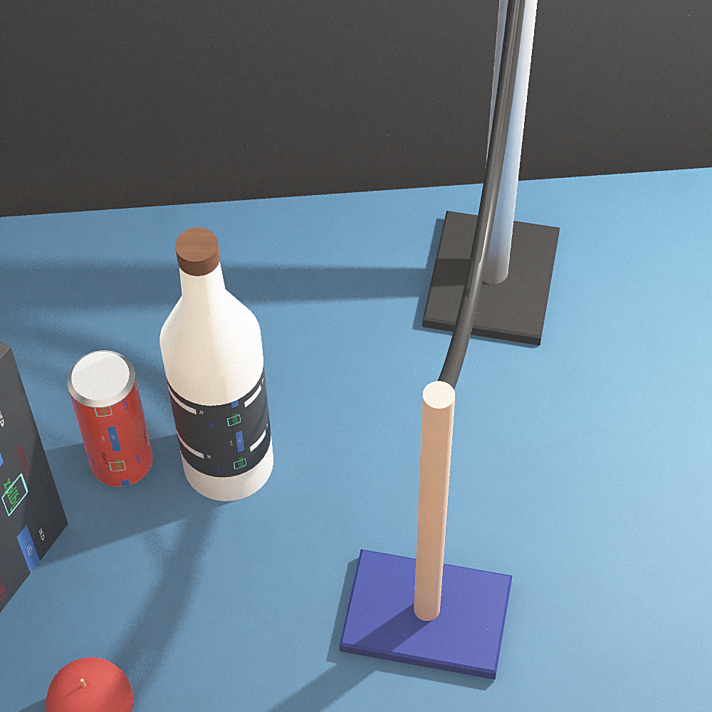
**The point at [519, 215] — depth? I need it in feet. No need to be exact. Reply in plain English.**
It's 5ft away.

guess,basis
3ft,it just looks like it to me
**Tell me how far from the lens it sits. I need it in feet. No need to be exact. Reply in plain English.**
5ft from the camera.

